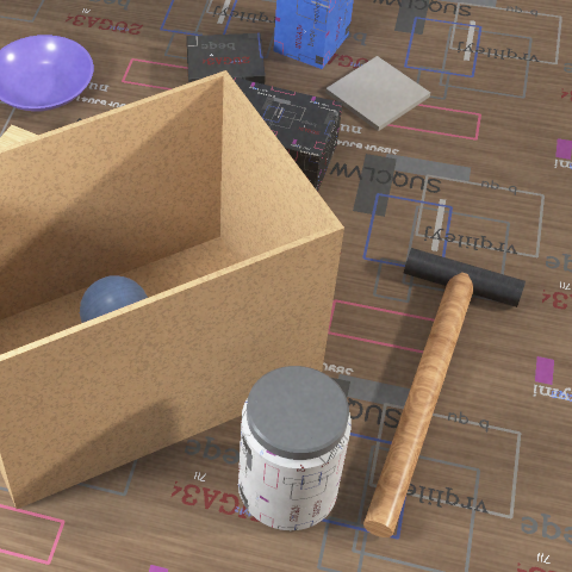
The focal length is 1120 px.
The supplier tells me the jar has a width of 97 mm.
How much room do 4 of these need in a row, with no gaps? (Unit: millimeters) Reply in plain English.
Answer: That comes to 388 mm.
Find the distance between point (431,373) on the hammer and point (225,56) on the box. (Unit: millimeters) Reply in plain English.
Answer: I get 555 mm.
